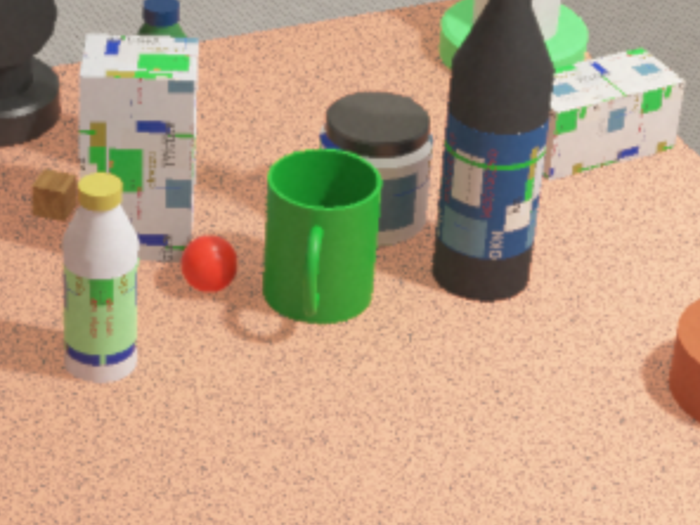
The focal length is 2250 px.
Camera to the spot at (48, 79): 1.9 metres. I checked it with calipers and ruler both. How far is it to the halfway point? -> It works out to 0.95 metres.
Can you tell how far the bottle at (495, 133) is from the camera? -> Depth: 1.64 metres.
